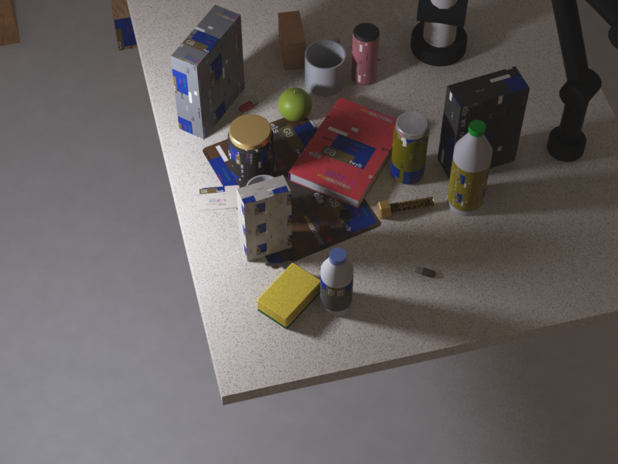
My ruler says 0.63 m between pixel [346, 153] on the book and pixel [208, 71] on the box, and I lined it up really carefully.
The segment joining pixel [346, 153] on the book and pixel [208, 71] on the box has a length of 0.63 m.
